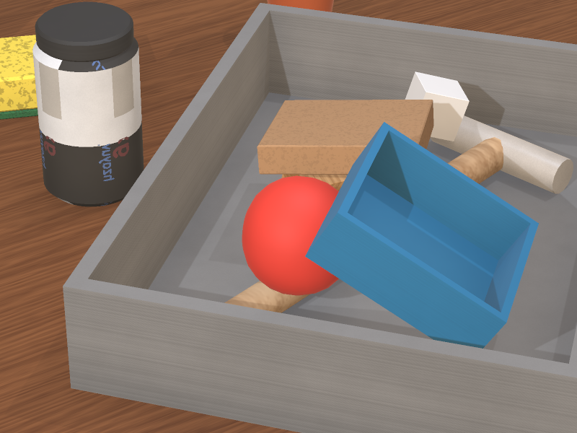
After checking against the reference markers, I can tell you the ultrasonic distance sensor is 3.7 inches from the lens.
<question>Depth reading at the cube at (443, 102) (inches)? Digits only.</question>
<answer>44.2</answer>
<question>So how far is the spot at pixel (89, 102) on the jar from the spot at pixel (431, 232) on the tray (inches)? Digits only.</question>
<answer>10.1</answer>
